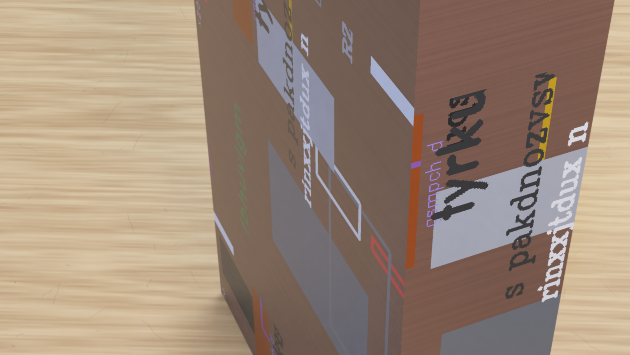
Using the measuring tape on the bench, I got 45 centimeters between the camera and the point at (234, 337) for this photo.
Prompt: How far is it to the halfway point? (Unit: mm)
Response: 225

